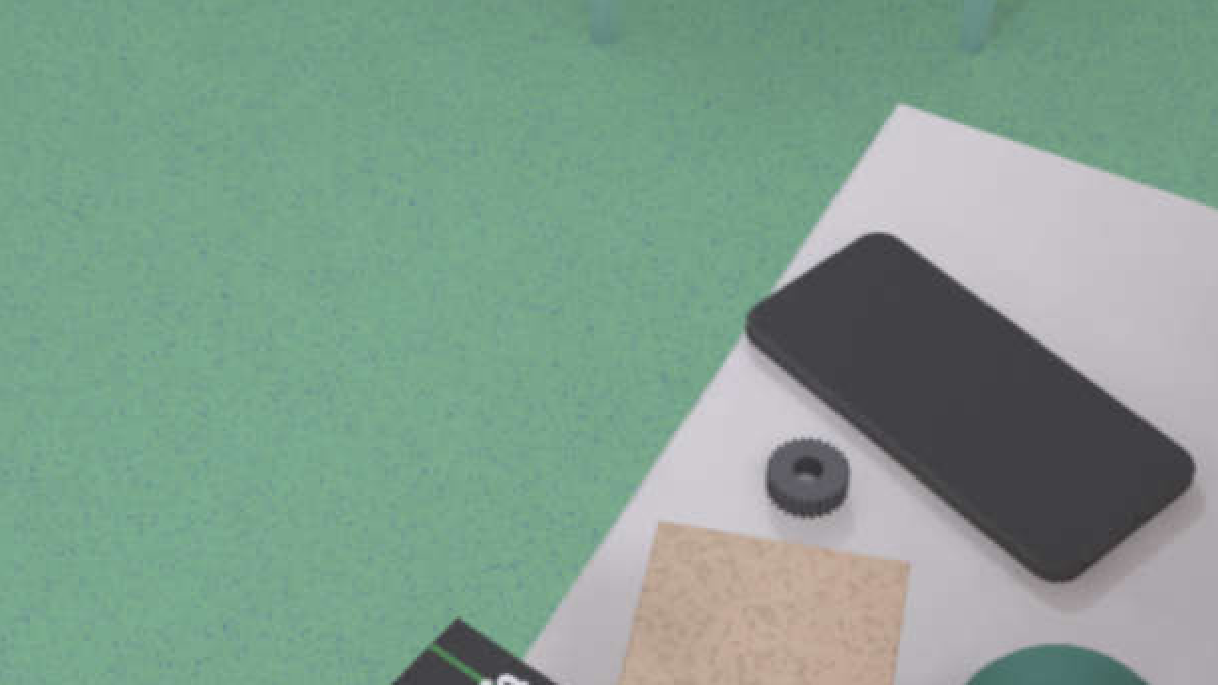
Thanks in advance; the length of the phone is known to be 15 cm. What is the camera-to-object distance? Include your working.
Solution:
True size ≈ 15.0 cm (from the question)
Edges: (810, 268), (1134, 533)
Size in pixels = √((1134 - 810)² + (533 - 268)²) = 419 px
Focal length ≈ 1890 px
Depth = focal length × true size / size in pixels = 1890 × 15.0 / 419 = 67.7 cm
